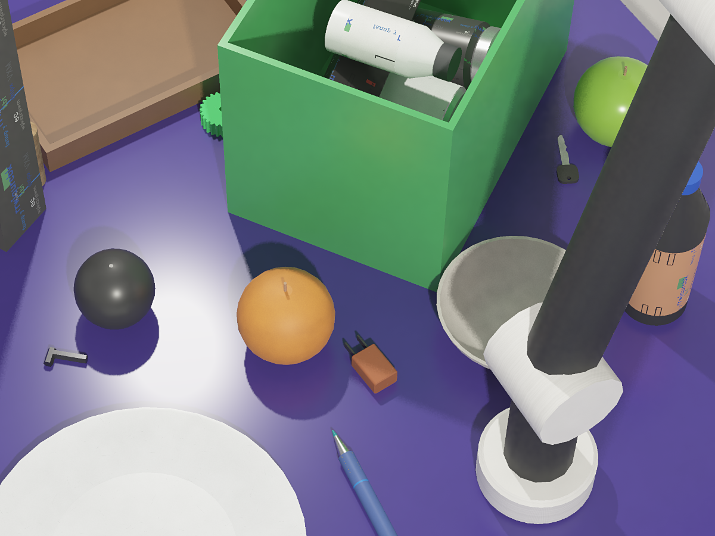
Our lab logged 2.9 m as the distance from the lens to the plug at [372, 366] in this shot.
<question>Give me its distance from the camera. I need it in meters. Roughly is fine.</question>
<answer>2.9</answer>
